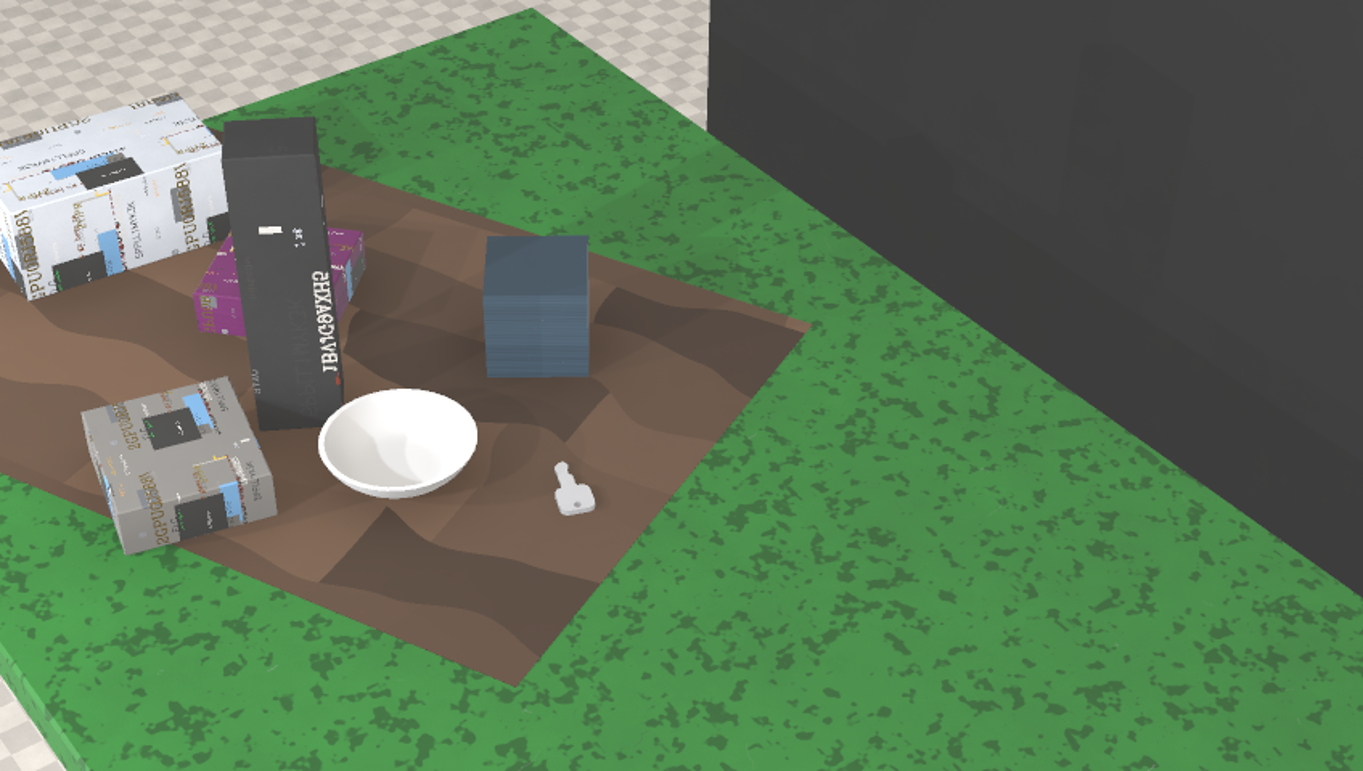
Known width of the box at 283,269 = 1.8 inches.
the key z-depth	43.6 inches
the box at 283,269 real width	1.8 inches
